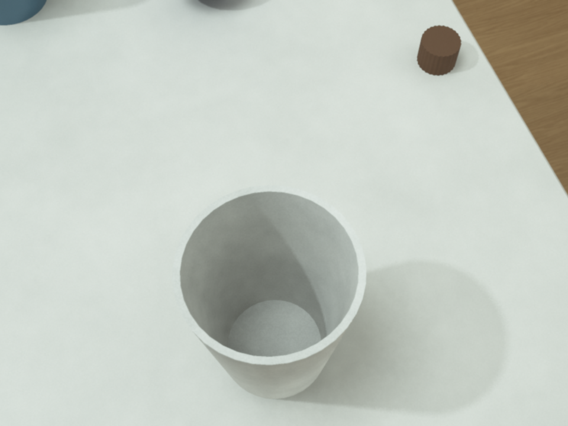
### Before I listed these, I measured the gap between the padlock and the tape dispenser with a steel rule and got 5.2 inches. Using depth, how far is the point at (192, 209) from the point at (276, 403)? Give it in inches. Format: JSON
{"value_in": 4.6}

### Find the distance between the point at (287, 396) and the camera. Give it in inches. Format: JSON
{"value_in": 14.5}

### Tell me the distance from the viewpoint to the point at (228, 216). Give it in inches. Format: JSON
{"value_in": 12.5}

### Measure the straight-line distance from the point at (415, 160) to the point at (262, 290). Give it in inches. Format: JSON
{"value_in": 4.8}

